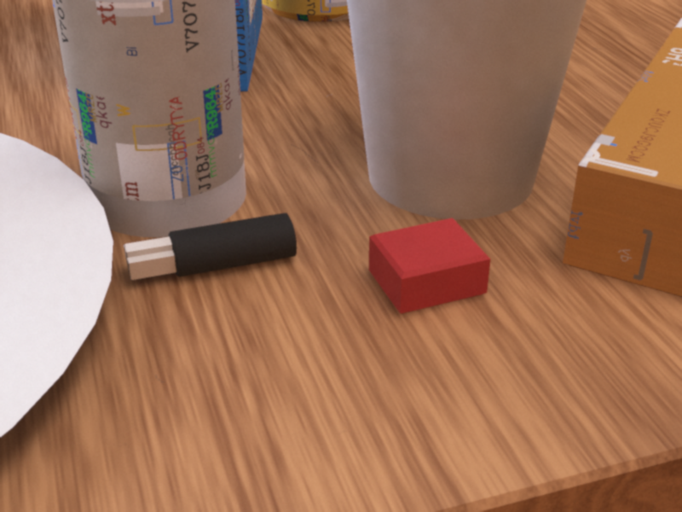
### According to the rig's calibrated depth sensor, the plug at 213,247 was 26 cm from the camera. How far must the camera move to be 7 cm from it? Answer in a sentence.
Going by the figure you gave, it's 19 cm.

